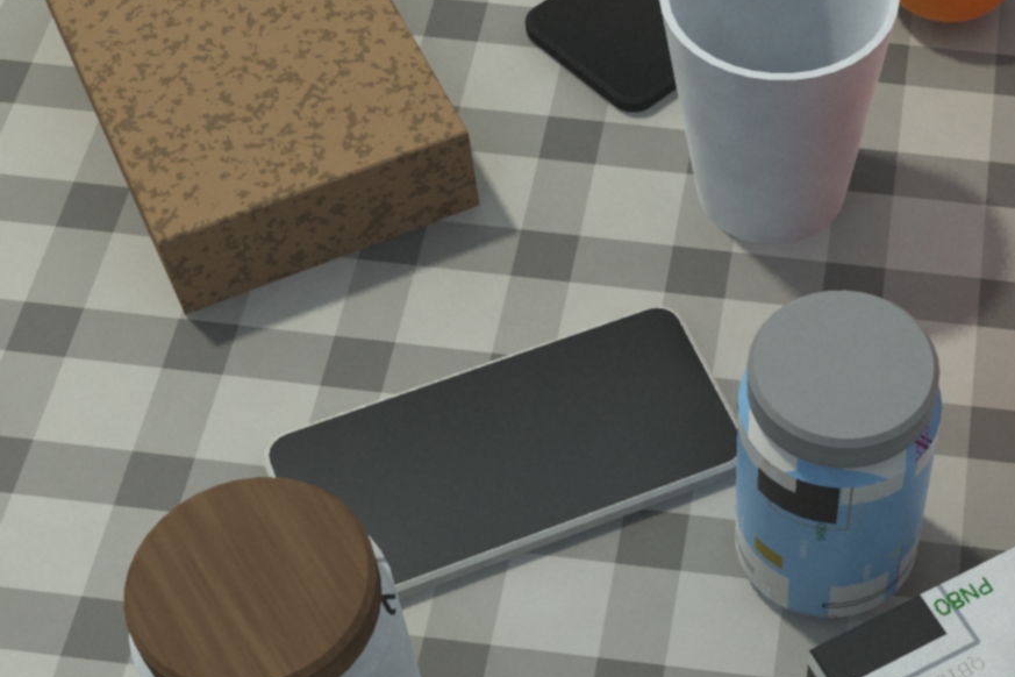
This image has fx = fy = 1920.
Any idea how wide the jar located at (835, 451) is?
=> Roughly 6 cm
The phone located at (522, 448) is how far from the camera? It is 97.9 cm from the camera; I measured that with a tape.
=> 97.9 cm
